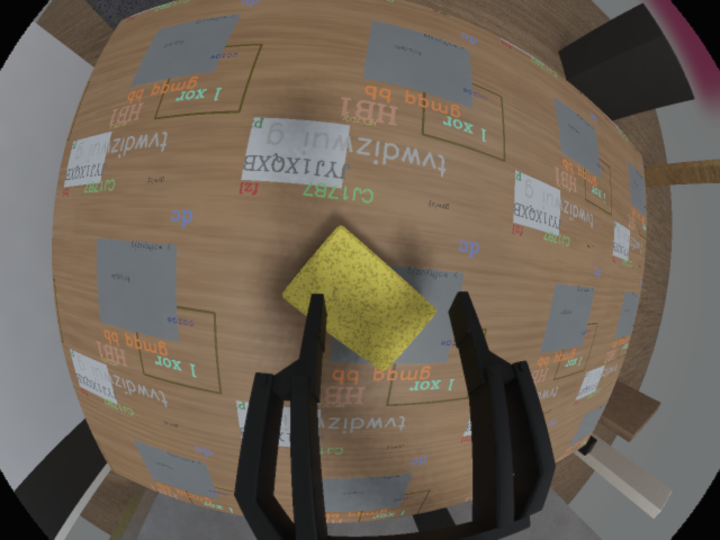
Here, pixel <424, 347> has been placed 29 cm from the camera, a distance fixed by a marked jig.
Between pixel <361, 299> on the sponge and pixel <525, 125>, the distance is 34.6 cm.
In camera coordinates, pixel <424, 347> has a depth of 29 cm.
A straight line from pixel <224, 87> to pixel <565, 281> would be 55.5 cm long.
